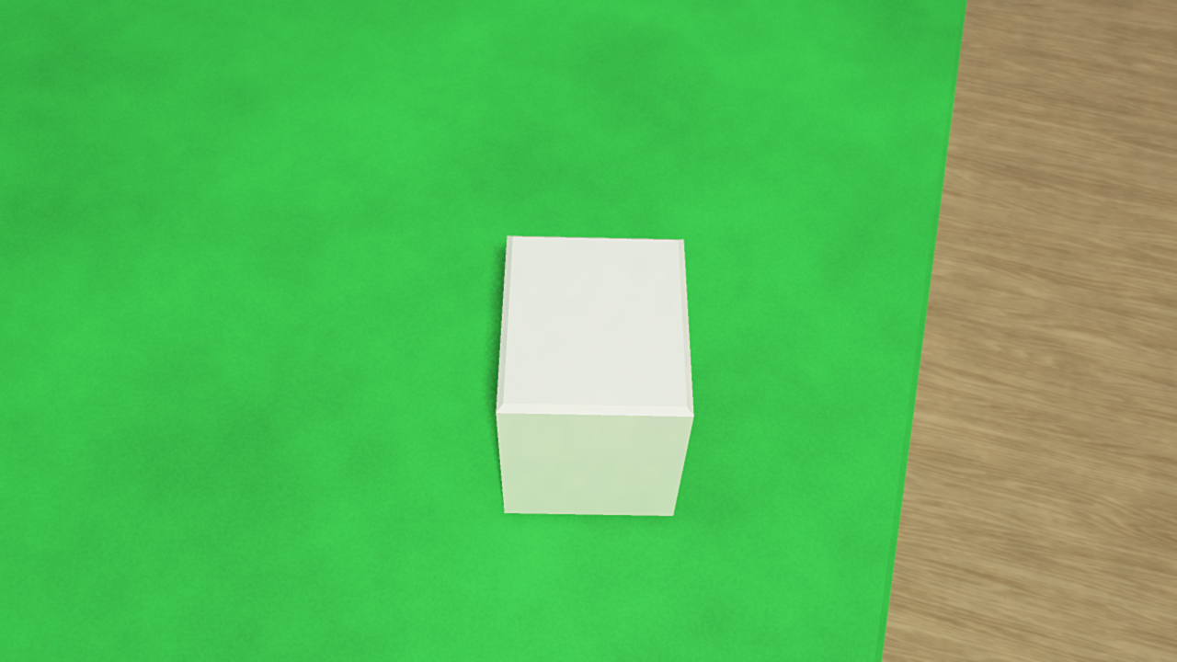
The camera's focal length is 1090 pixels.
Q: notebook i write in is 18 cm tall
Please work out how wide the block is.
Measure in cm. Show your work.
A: Depth ≈ 22.5 cm
Edge pixels: (499, 374), (691, 377)
Size in the image = sqrt((691 - 499)^2 + (377 - 374)^2) = 192 px
True size = depth * size in the image / focal length = 22.5 * 192 / 1090 = 4.0 cm
